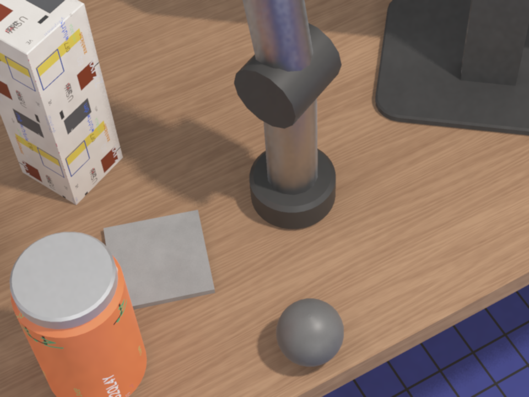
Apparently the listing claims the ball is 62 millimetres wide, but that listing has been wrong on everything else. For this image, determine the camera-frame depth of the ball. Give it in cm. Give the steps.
Physical size: about 5.5 cm
Opposite edges: (276, 332), (343, 332)
Size in the image = 343 - 276 = 67 px
Focal length: about 1110 px
Depth = focal length * physical size / size in the image = 1110 * 5.5 / 67 = 91.1 cm
